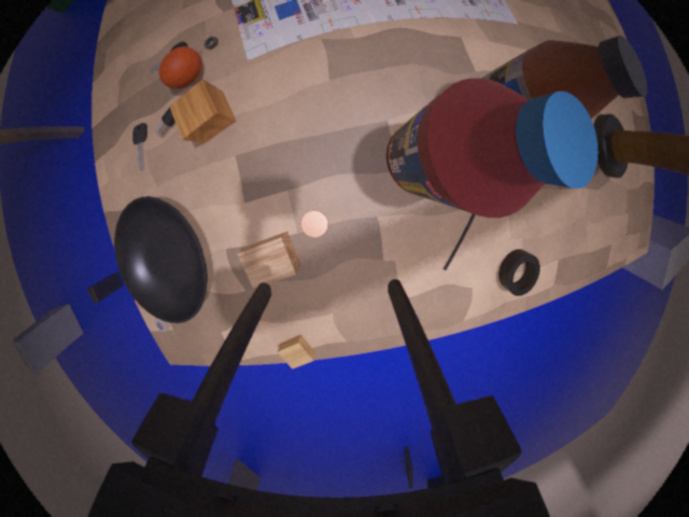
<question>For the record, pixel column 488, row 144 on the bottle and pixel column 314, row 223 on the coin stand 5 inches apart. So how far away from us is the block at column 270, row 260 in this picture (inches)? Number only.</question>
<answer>6</answer>
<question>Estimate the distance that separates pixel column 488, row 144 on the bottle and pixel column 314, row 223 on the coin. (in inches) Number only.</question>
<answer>5</answer>
